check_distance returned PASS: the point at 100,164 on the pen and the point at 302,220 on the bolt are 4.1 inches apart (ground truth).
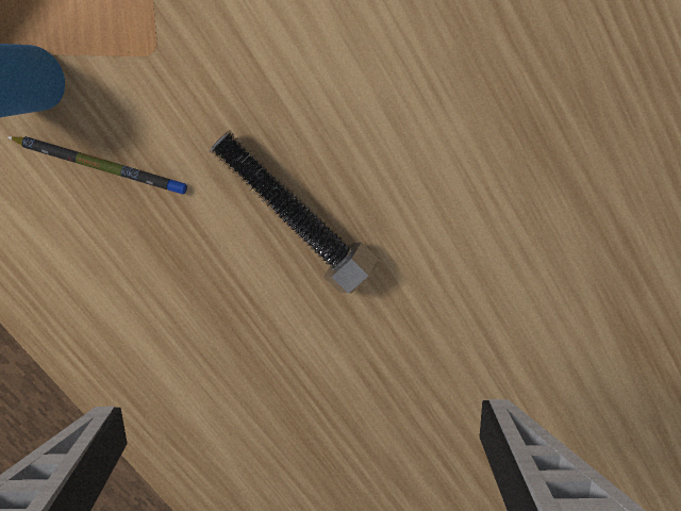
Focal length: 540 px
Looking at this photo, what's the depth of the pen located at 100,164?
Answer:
The camera is 10.5 inches from the pen located at 100,164.
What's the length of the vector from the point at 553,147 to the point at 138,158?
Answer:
Straight line: 8 inches.
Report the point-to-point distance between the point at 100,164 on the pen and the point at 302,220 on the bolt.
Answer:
4.1 inches, going by the figure you gave.
